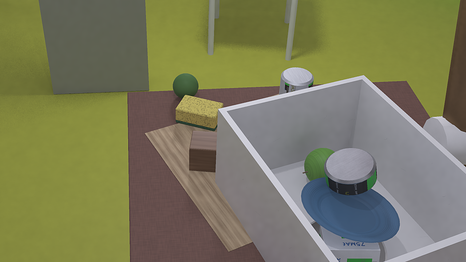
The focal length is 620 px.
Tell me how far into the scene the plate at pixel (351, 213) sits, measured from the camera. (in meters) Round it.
1 meter
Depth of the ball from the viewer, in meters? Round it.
1.33 meters
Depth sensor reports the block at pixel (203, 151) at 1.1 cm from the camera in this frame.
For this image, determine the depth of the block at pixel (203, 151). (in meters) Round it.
It looks closer to 1.15 meters, so I'd double-check that 1.1 cm.
